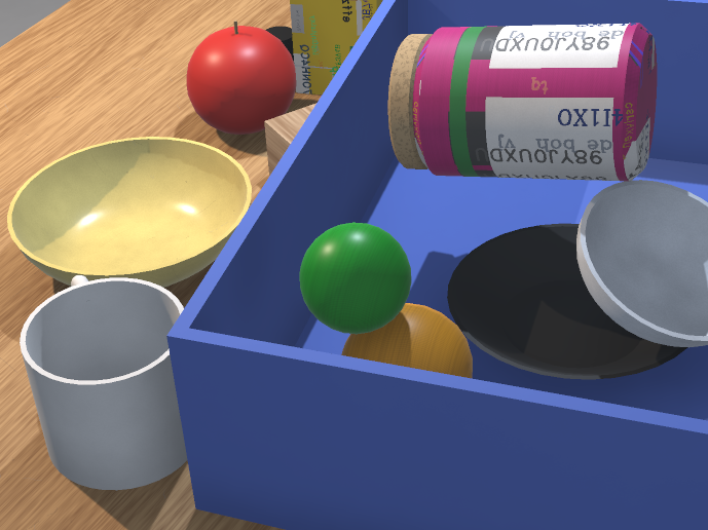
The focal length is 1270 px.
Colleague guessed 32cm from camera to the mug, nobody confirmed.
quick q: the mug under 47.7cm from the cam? No
